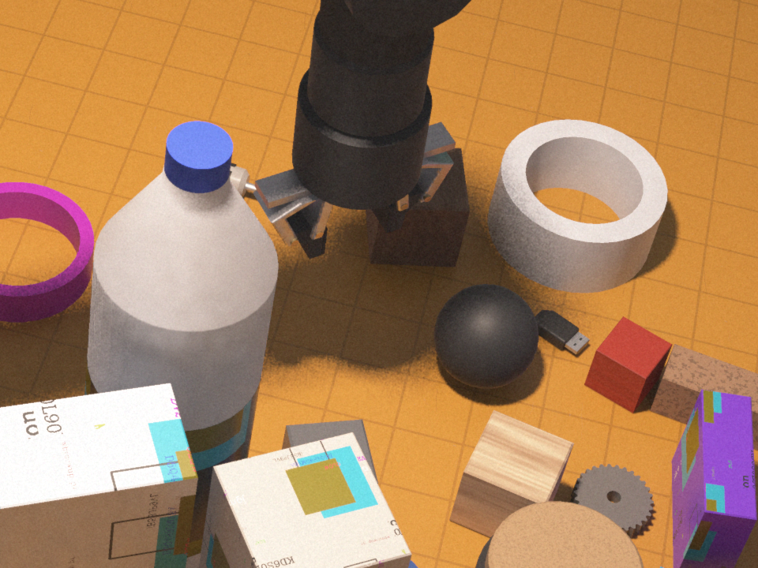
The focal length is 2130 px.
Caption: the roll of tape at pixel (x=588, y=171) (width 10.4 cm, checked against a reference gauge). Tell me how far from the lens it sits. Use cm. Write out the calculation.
Real size ≈ 10.4 cm (as stated)
Edges: (497, 180), (656, 232)
Apparent size = √((656 − 497)² + (232 − 180)²) = 167 px
Distance from the camera = focal length × real size / apparent size = 2130 × 10.4 / 167 = 132.6 cm
